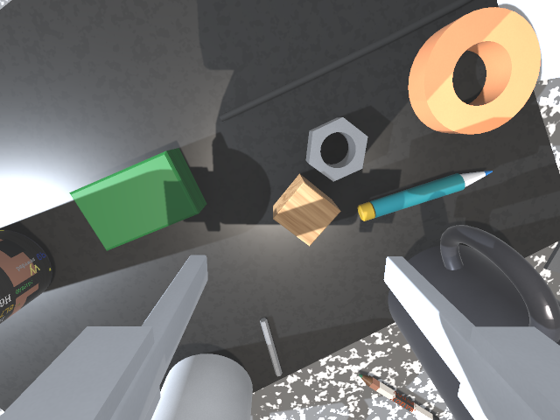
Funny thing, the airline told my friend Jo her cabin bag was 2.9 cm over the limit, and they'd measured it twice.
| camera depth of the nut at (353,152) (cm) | 17.1 |
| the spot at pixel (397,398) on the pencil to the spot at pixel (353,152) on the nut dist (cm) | 20.6 |
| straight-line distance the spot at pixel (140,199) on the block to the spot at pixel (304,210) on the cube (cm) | 9.5 |
